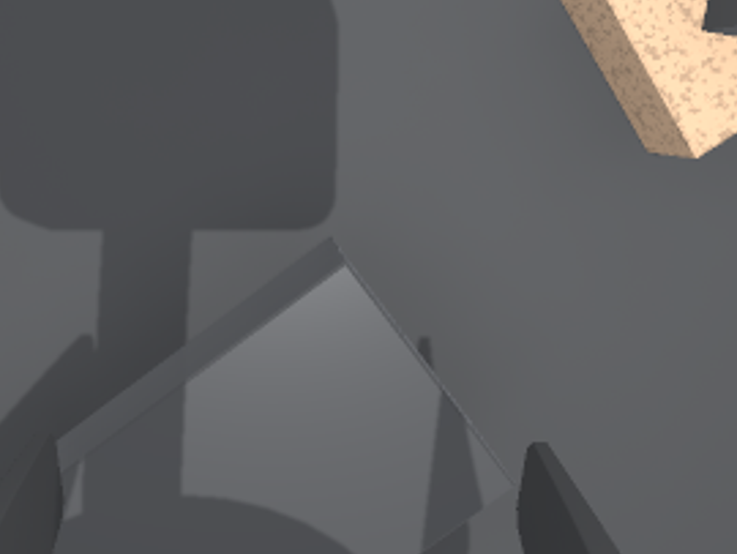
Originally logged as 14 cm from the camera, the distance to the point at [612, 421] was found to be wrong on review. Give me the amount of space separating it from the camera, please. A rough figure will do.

Close to 26 cm.

